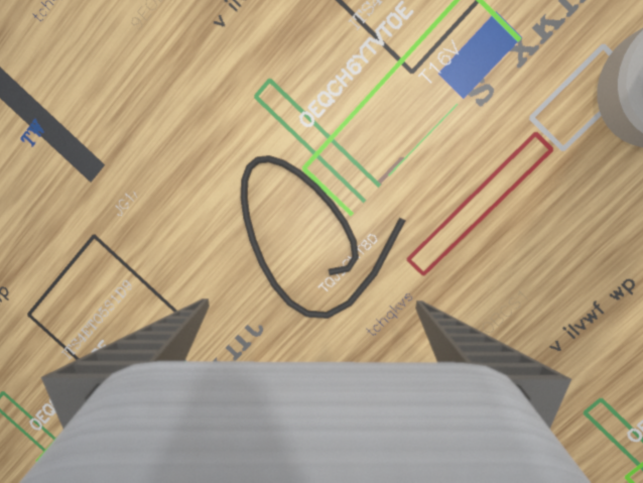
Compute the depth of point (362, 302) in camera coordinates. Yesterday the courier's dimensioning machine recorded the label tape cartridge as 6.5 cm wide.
Approximately 25 cm.

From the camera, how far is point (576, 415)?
Somewhere near 25 cm.

